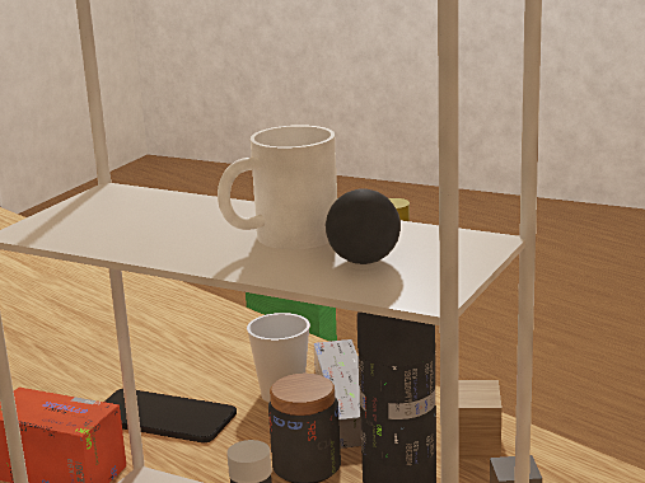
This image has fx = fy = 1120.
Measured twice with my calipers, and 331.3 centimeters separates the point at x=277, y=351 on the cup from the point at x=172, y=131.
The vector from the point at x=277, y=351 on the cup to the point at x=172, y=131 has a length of 331.3 centimeters.
